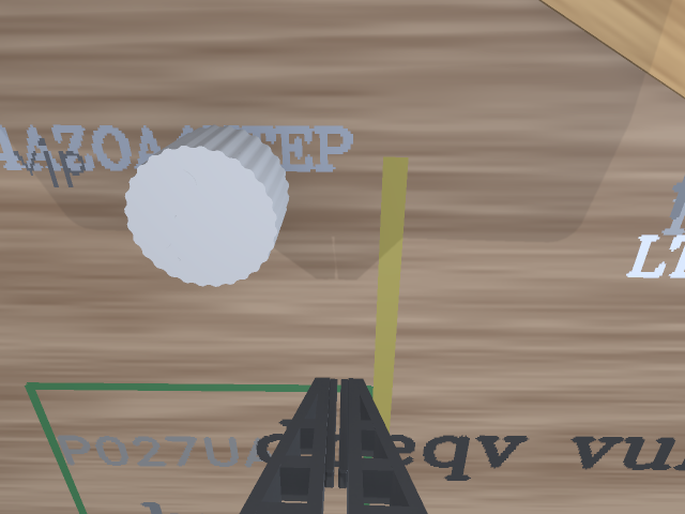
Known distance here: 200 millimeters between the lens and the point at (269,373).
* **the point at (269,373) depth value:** 200 millimeters
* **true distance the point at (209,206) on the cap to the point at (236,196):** 9 millimeters
